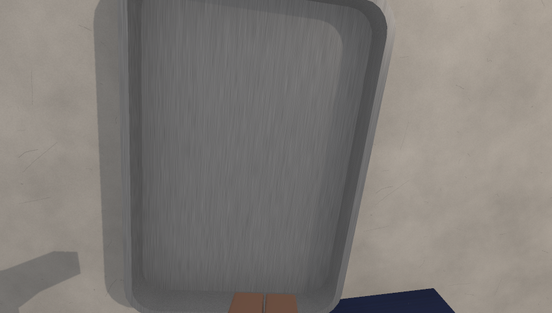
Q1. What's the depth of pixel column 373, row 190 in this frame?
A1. Roughly 9 inches.

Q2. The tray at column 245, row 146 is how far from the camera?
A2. Roughly 9 inches.

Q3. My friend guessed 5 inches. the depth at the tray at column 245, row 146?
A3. Roughly 9 inches.

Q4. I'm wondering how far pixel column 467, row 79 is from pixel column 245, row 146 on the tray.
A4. Roughly 7 inches.

